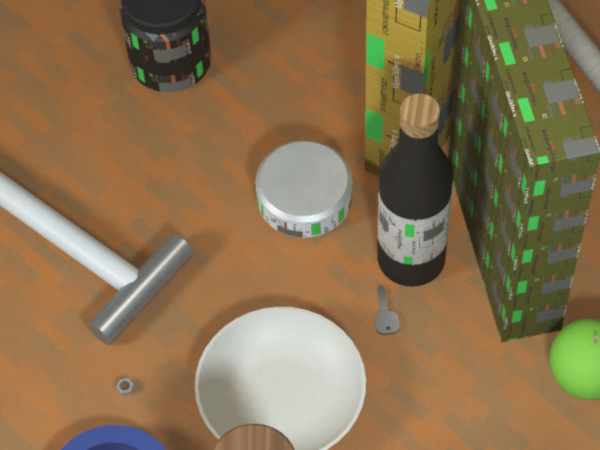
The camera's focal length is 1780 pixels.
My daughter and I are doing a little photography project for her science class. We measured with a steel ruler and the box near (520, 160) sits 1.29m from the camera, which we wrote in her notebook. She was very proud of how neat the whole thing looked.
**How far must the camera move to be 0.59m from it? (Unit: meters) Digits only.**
0.7

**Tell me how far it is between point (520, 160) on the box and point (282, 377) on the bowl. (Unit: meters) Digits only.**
0.32

